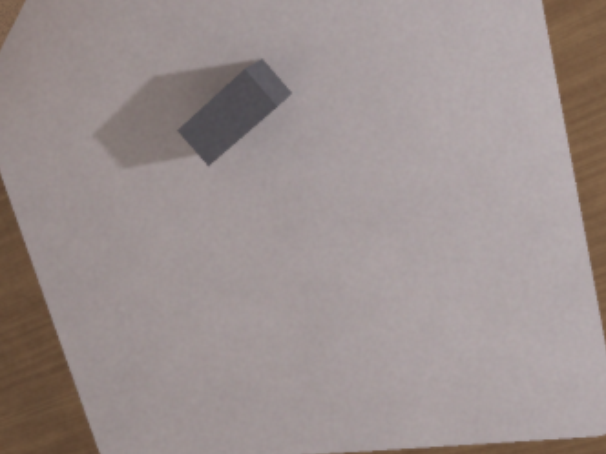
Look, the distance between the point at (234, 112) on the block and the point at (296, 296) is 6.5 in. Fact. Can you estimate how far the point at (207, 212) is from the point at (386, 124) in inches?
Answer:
6 in
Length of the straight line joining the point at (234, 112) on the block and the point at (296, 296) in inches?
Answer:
6.5 in
